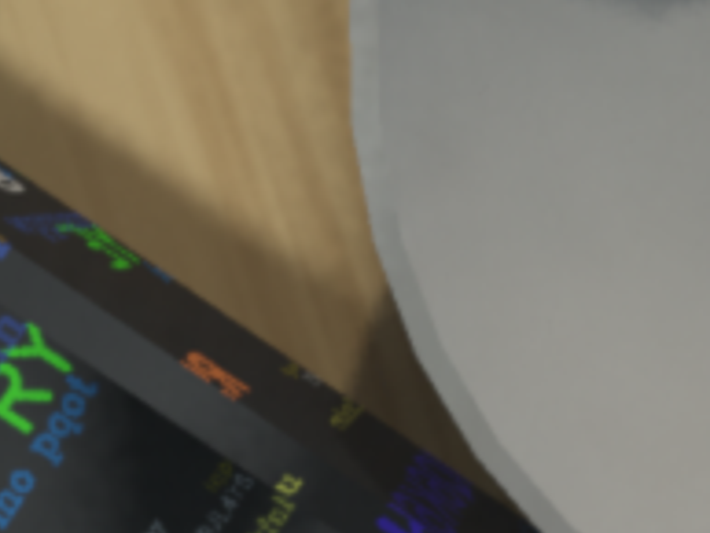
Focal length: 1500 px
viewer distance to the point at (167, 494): 0.218 meters
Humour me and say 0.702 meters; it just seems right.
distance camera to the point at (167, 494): 0.218 meters
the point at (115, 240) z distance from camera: 0.219 meters
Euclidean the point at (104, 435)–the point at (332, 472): 0.051 meters
